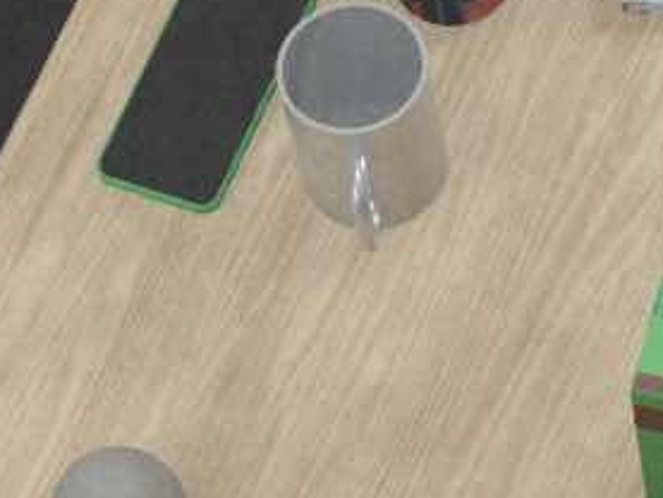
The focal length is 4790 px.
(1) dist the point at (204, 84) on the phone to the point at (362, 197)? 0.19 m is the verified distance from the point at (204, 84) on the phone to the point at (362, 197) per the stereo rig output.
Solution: I get 0.19 m.
